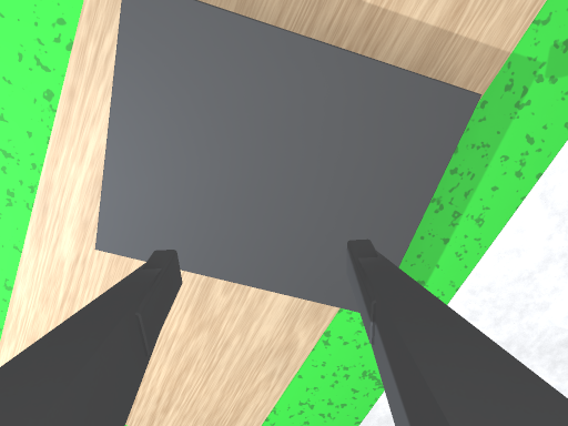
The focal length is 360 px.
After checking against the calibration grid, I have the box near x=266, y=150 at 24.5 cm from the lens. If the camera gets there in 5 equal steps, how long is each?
Going by the figure you gave, it's 4.9 cm.

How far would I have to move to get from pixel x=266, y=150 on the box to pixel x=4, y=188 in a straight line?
I get 22.8 cm.

